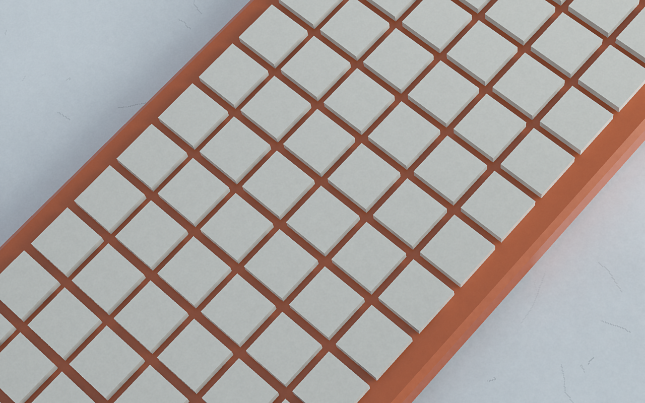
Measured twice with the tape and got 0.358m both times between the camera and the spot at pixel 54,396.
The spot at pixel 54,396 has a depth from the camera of 0.358m.
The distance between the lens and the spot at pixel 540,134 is 0.372m.
